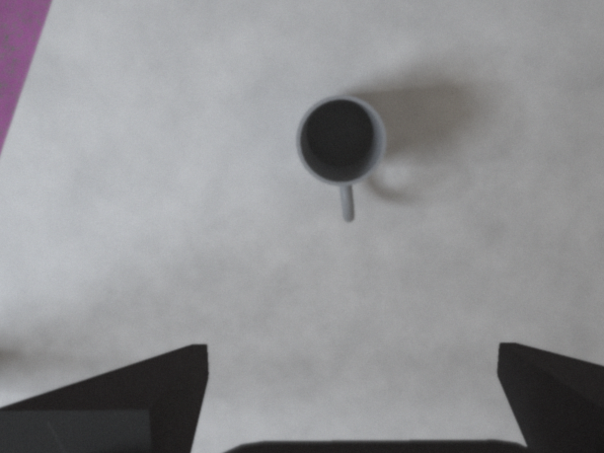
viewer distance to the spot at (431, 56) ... 0.51 meters
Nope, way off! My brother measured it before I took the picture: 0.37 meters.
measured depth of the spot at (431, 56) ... 0.37 meters
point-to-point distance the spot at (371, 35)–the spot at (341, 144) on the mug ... 0.07 meters
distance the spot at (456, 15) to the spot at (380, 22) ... 0.05 meters
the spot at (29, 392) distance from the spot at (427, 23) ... 0.38 meters
